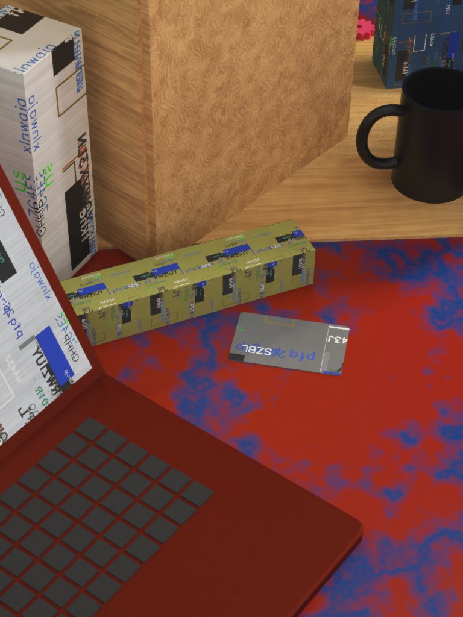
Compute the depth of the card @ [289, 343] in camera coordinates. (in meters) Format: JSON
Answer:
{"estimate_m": 1.005}
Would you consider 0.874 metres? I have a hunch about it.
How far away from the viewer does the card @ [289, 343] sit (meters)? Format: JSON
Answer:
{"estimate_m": 1.005}
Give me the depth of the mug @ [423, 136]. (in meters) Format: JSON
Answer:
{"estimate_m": 1.088}
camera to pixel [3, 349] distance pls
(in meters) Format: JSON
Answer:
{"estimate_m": 0.901}
